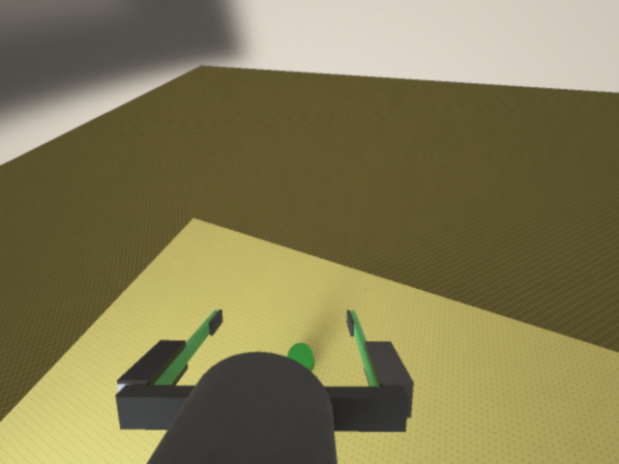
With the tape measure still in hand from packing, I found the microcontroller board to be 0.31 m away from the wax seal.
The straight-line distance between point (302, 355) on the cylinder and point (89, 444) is 0.385 m.
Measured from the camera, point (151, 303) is 0.514 m away.
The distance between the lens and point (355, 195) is 2.014 m.
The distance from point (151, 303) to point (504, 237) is 2.152 m.
